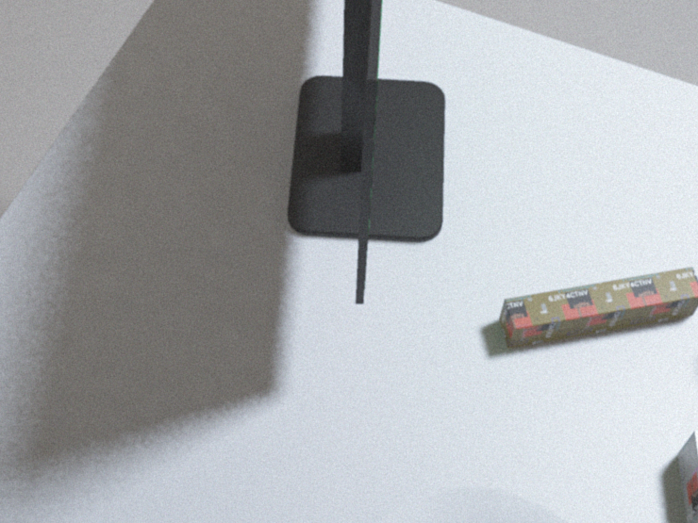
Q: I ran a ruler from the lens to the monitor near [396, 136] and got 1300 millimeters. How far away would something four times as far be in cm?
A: 520 centimetres
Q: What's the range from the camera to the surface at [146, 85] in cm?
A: approx. 134.5 centimetres
